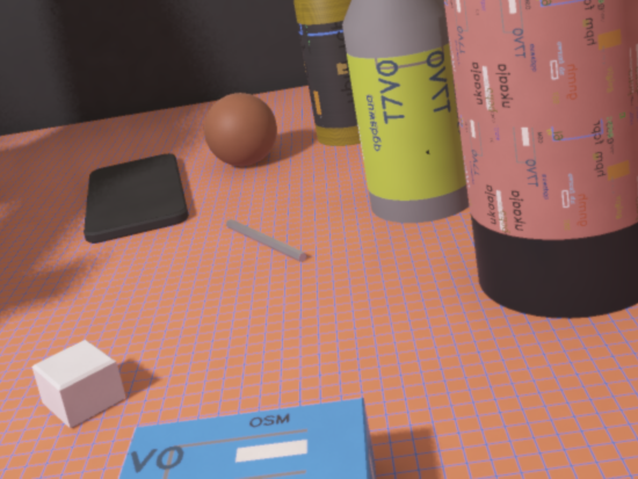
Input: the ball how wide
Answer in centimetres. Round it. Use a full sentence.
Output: Width-wise, the ball comes in at 5 centimeters.
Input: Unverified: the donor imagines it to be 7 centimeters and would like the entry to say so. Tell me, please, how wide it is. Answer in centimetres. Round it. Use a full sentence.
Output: Measured across, the ball comes to 5 centimeters.
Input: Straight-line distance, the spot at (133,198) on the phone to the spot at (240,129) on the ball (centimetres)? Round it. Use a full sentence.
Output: Between the spot at (133,198) on the phone and the spot at (240,129) on the ball, the distance is 9 centimeters.
